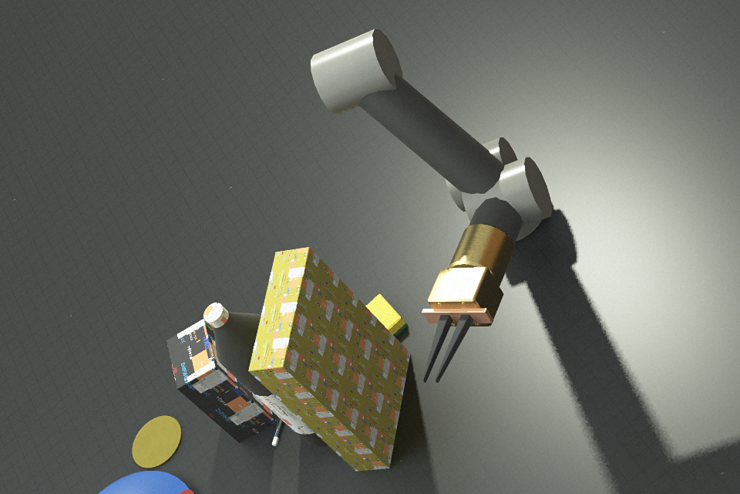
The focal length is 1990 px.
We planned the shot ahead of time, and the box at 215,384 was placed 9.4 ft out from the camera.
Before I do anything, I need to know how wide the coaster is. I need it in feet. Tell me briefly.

0.3 ft

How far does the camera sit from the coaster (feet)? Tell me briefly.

The depth is 10 ft.

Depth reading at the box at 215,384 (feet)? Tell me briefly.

9.4 ft from the camera.

